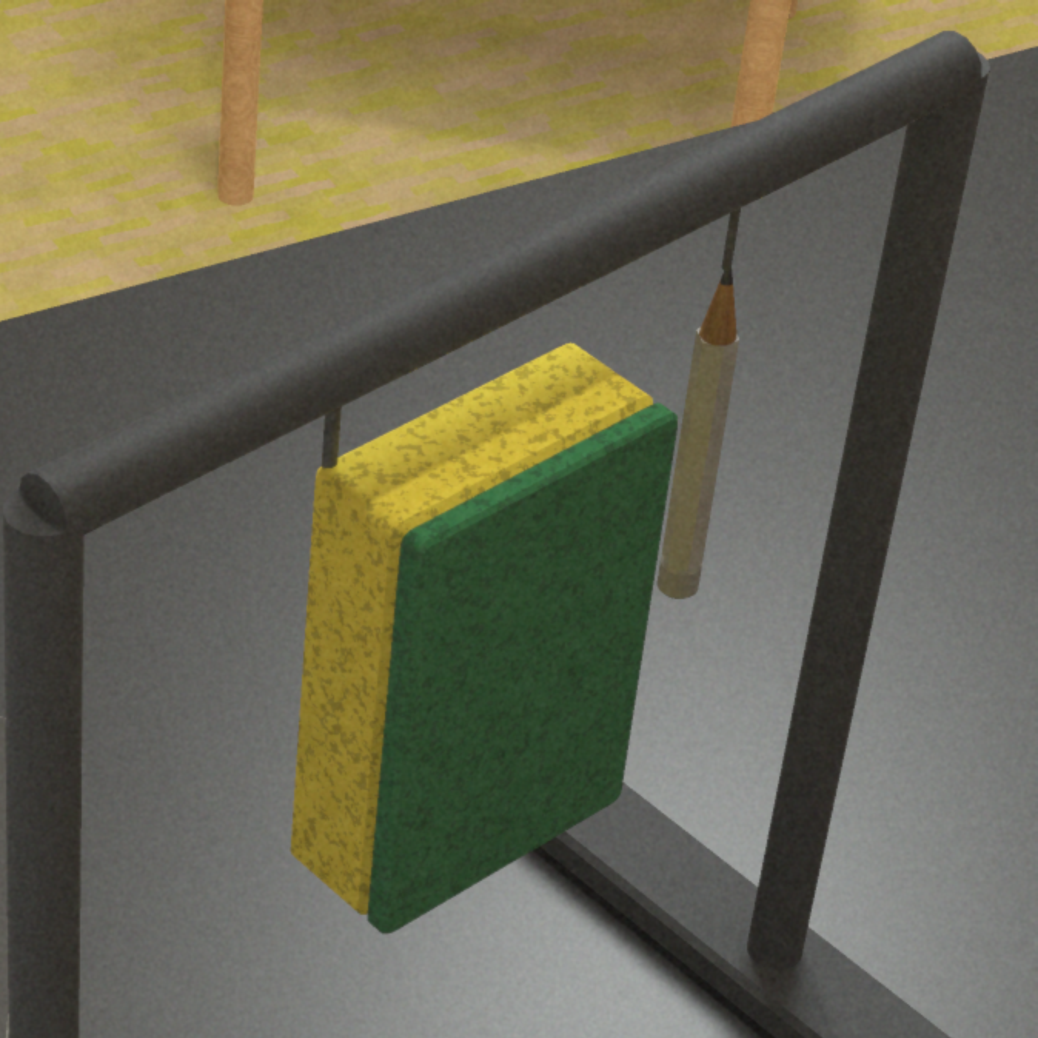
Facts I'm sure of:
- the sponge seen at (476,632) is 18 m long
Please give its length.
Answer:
That 18 m doesn't fit this picture. I'd estimate 0.117 m.
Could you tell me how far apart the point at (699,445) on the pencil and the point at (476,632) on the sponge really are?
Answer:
About 0.098 m, straight-line.
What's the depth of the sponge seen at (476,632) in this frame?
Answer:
I'd estimate 0.679 m.
